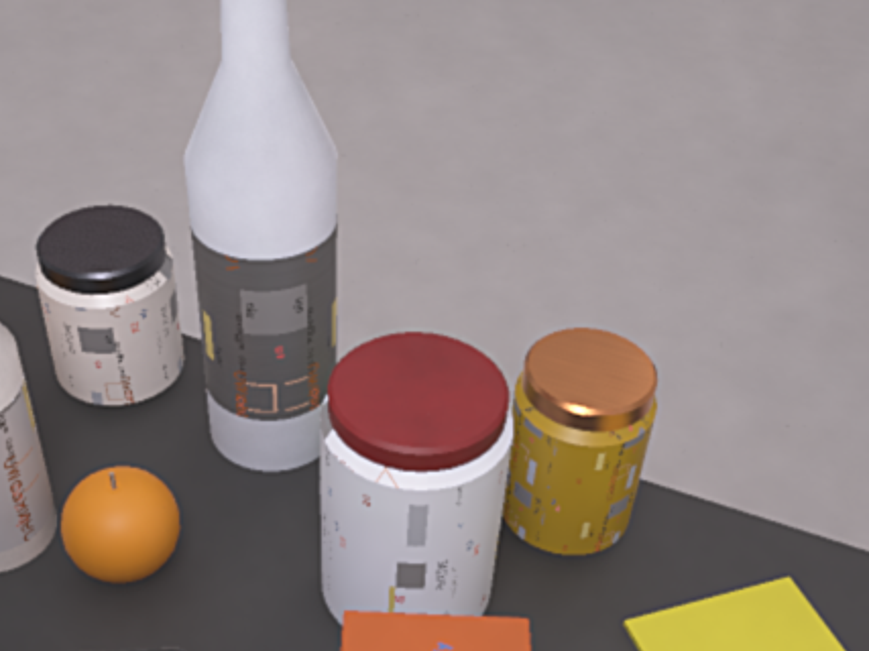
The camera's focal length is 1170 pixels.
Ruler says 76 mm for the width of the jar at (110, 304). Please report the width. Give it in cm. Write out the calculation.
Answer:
True size ≈ 7.6 cm (your figure)
There's nothing to calculate: the width is 7.6 cm.
